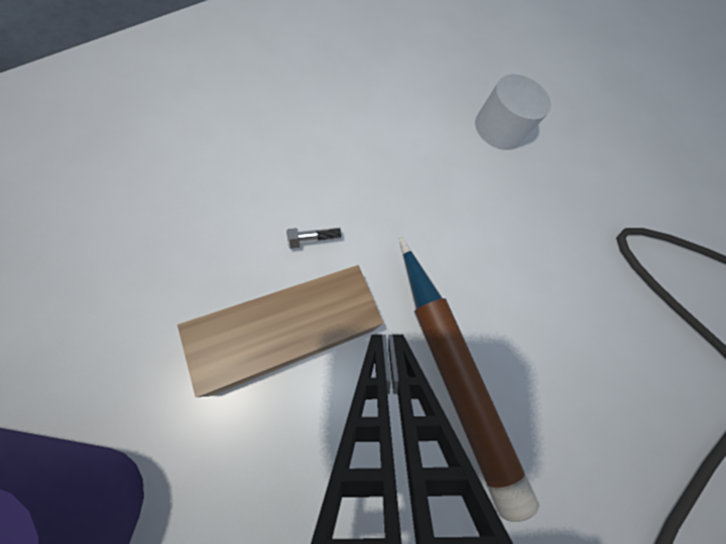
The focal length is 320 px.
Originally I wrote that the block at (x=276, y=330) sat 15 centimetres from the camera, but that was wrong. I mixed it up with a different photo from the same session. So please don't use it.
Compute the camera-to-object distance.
12.4 centimetres

